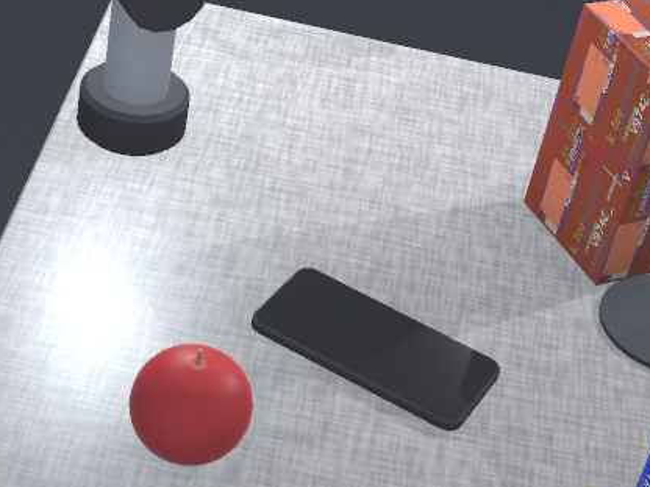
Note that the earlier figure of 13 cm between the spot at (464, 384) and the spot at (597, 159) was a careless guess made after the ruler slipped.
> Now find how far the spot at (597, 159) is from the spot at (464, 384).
19.1 cm.
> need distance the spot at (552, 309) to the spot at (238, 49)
34.3 cm.
